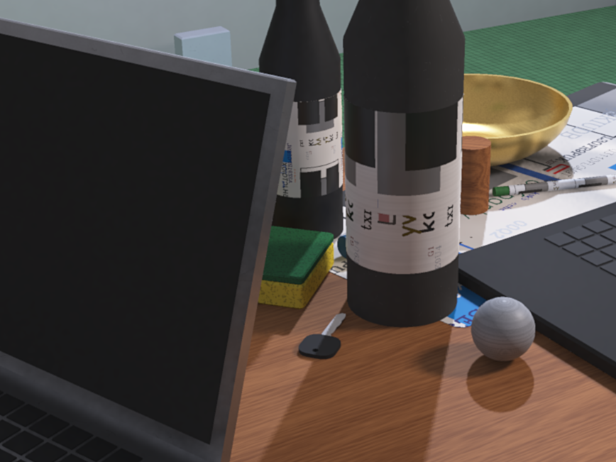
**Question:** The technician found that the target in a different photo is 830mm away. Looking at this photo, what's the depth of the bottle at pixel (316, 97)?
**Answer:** About 833mm

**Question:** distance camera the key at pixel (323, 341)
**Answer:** About 749mm

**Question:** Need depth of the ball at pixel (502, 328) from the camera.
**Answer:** About 704mm

